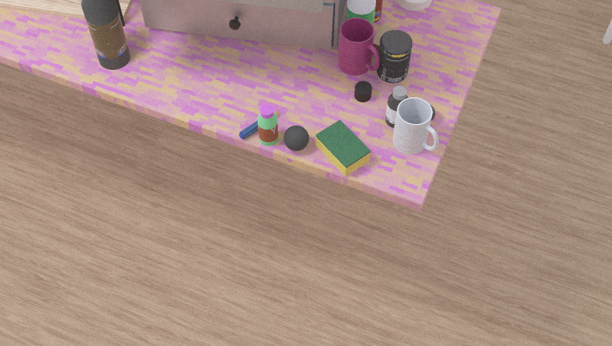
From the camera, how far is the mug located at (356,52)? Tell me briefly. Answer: The z-distance from the camera to the mug located at (356,52) is 1.84 metres.
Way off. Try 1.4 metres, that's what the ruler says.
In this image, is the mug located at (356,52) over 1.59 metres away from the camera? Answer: No.
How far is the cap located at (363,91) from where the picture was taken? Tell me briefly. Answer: Measured from the camera, the cap located at (363,91) is 1.4 metres away.
